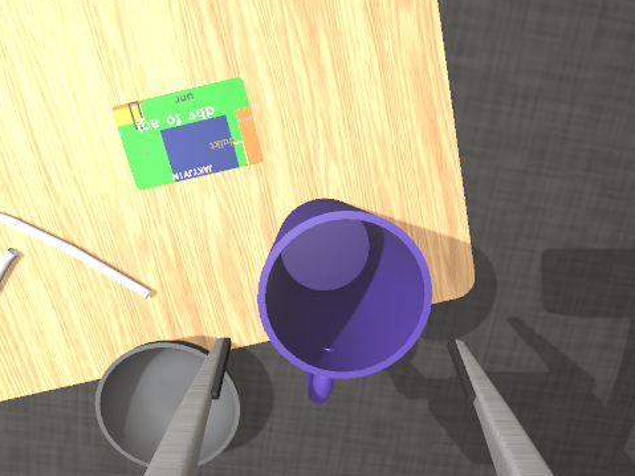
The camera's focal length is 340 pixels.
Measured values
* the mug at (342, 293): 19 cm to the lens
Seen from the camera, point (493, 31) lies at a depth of 19 cm.
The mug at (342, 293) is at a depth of 19 cm.
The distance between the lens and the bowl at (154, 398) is 21 cm.
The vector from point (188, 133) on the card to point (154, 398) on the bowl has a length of 16 cm.
